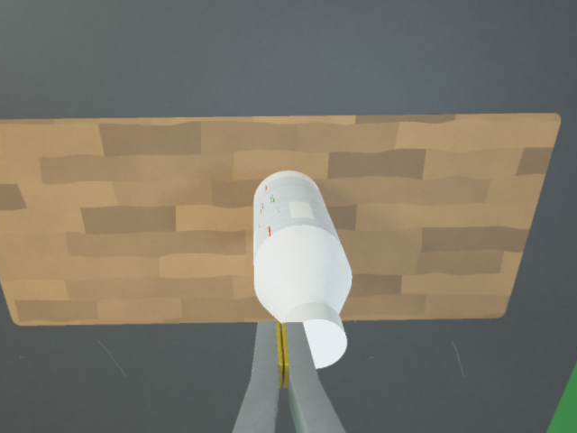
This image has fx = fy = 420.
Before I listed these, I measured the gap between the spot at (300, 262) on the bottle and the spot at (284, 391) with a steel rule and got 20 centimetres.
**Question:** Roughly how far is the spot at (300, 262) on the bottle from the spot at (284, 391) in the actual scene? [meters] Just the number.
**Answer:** 0.2

